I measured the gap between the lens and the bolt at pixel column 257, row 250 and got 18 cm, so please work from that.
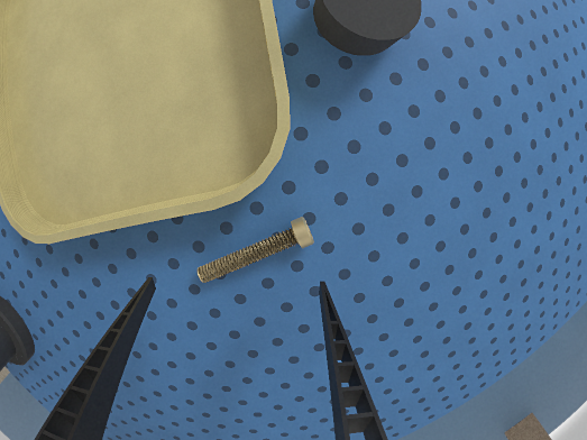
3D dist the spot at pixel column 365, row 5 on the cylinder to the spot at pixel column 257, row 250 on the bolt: 15.8 cm
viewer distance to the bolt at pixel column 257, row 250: 18 cm
